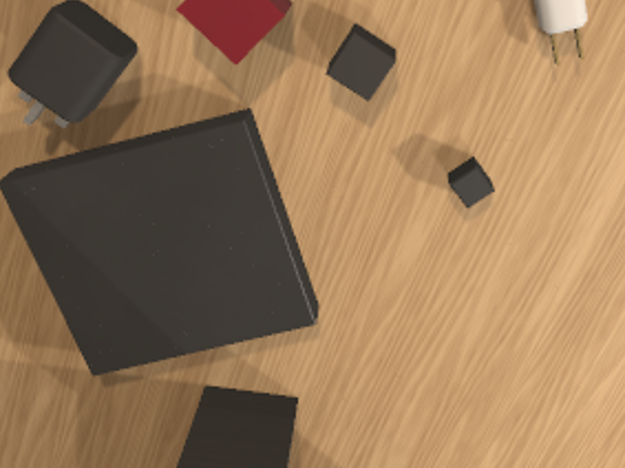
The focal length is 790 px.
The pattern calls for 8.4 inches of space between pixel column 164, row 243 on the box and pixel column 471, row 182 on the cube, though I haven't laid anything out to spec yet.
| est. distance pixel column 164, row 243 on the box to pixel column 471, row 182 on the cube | 6.8 inches |
